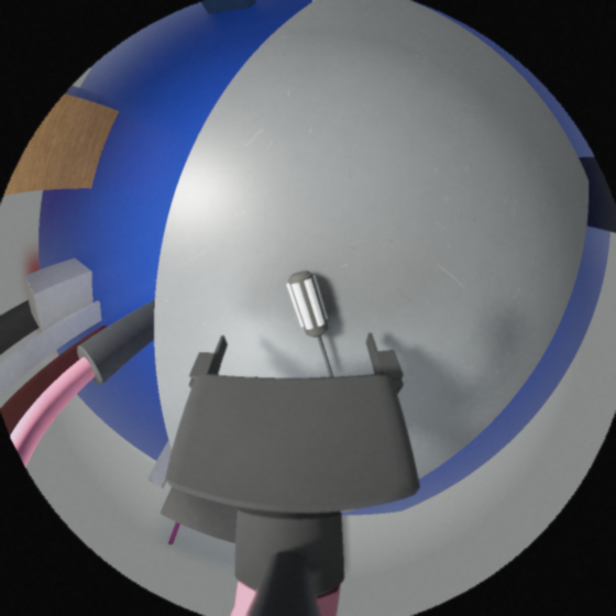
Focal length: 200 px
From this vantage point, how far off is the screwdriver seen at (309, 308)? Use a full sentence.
Seen from the camera, the screwdriver seen at (309, 308) lies at a depth of 0.14 m.
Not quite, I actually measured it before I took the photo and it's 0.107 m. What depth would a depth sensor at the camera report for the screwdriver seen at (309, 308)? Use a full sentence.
The z-distance from the camera to the screwdriver seen at (309, 308) is 0.107 m.
